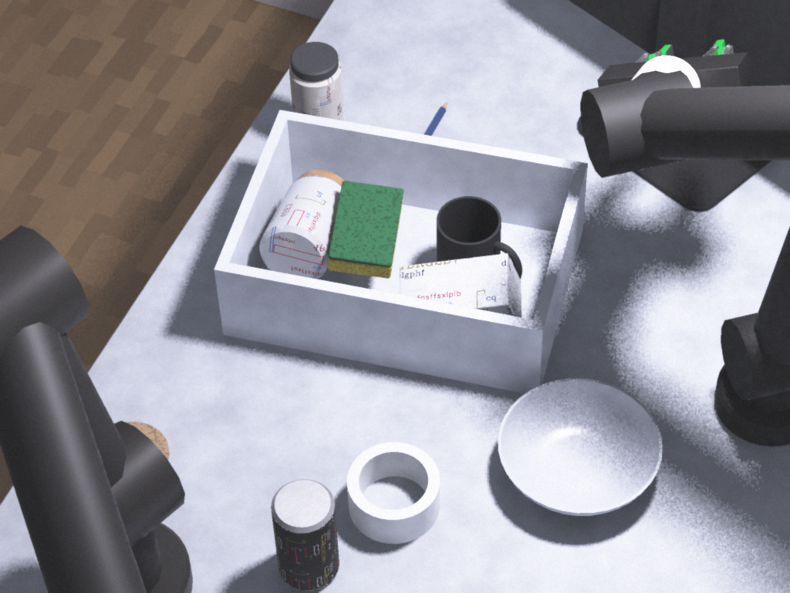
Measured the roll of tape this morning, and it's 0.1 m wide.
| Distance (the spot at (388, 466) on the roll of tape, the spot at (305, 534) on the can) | 0.2 m |
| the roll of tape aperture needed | 0.1 m |
